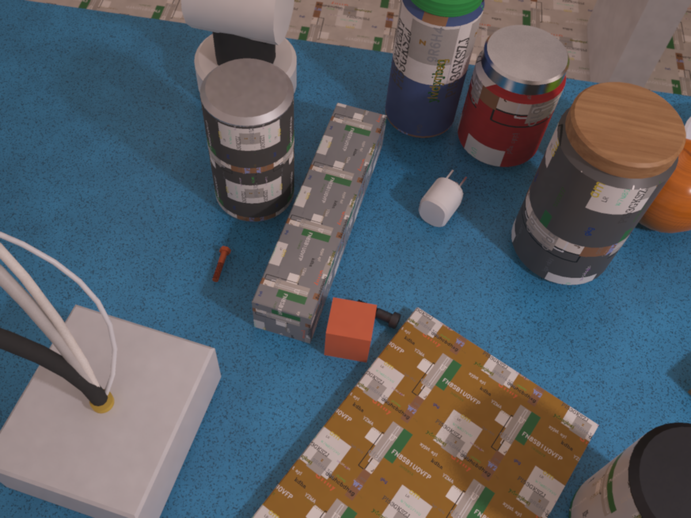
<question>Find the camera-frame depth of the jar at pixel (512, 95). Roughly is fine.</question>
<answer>0.56 m</answer>
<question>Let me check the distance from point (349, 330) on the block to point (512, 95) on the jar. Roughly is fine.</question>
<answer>0.23 m</answer>
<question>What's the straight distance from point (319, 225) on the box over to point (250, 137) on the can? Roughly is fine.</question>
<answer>0.09 m</answer>
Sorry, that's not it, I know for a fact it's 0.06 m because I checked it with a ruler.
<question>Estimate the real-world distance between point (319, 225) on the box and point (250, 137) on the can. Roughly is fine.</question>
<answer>0.06 m</answer>
